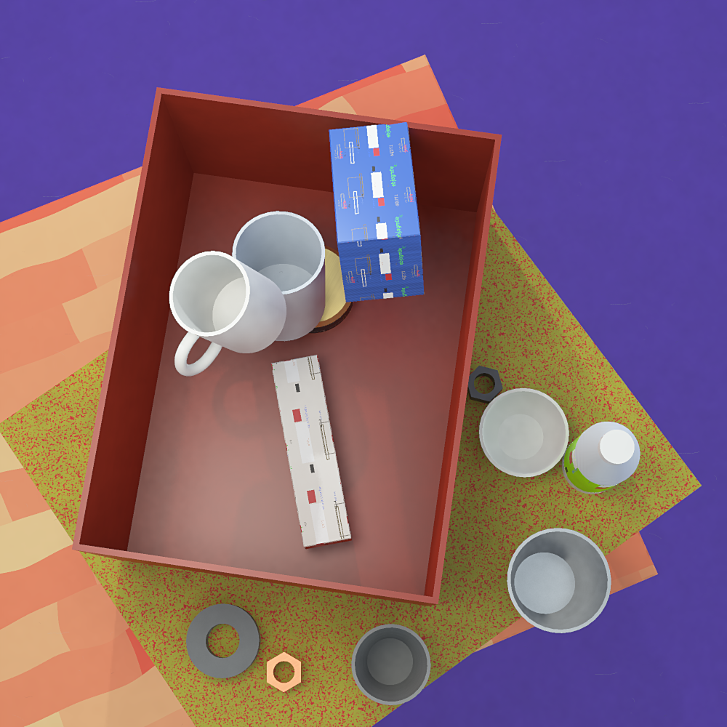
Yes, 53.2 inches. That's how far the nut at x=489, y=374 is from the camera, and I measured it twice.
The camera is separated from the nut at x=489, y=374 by 53.2 inches.
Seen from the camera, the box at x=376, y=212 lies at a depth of 44.6 inches.
